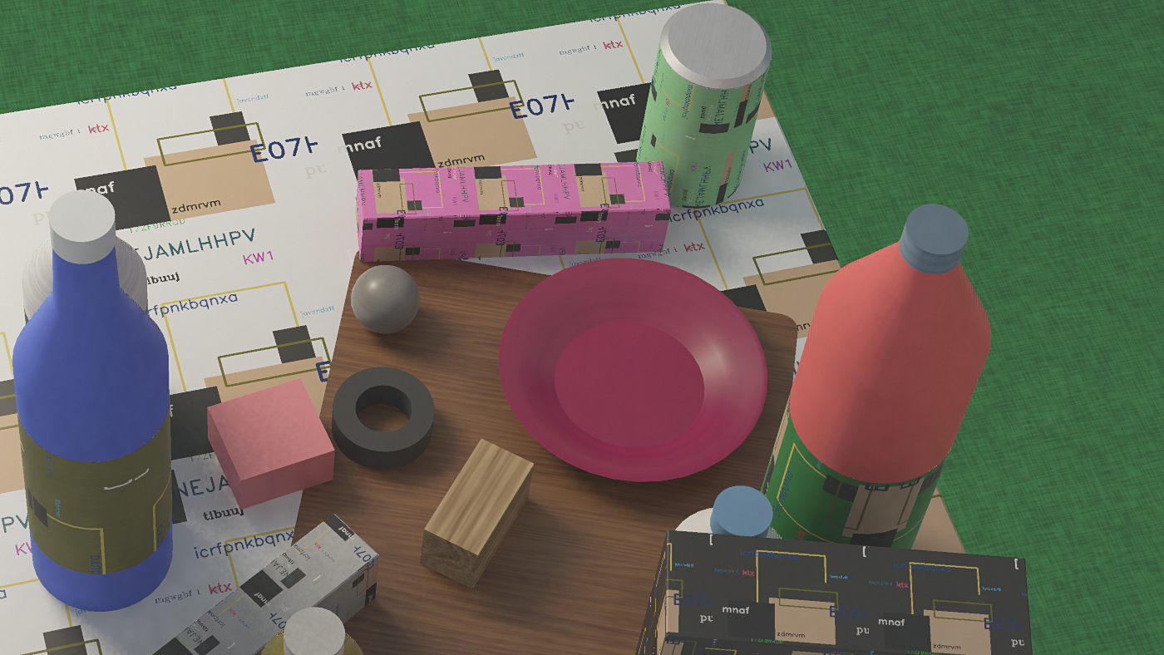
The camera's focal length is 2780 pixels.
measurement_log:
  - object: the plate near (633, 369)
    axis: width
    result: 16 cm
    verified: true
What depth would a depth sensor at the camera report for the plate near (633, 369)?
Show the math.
Actual span ≈ 16.0 cm, as given
Endpoints: (501, 336), (763, 402)
Span in pixels = √((763 - 501)² + (402 - 336)²) = 270 px
Depth = focal length × actual span / span in pixels = 2780 × 16.0 / 270 = 164.7 cm
